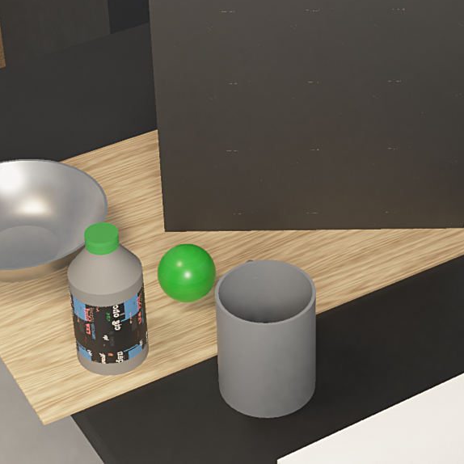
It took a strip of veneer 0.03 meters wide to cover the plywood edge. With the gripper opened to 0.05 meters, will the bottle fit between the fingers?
no

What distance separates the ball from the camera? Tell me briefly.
The ball sits 1.4 meters from the camera.

